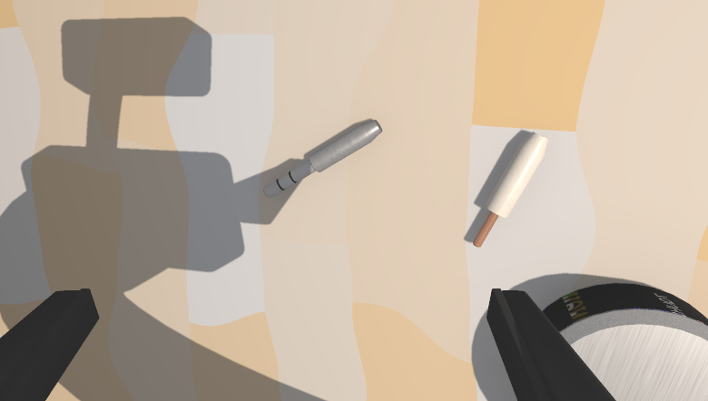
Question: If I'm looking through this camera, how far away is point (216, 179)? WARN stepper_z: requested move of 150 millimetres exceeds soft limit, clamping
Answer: About 242 millimetres

